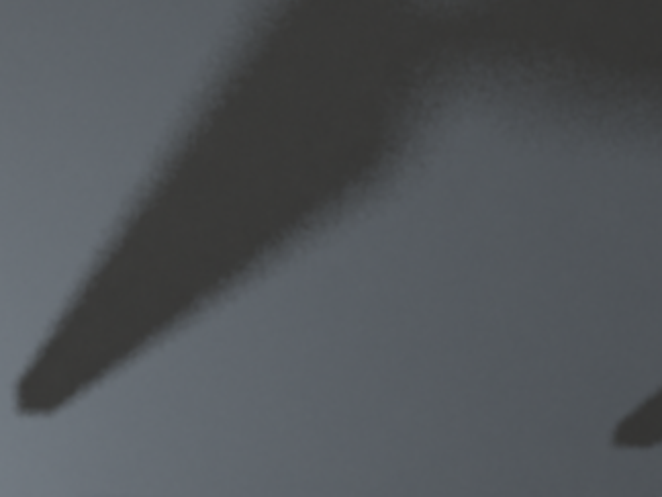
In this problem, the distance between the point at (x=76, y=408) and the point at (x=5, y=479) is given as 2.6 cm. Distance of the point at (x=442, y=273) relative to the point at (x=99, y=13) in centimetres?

The Euclidean distance from the point at (x=99, y=13) to the point at (x=442, y=273) measures 8.3 cm.

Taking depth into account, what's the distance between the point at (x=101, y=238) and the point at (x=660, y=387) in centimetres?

The 3D distance between the point at (x=101, y=238) and the point at (x=660, y=387) comes to 12.2 cm.

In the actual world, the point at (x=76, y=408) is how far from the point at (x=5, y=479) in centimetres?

Measured in 3D, the distance from the point at (x=76, y=408) to the point at (x=5, y=479) is 2.6 cm.

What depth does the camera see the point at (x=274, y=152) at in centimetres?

The distance between the lens and the point at (x=274, y=152) is 19.7 cm.

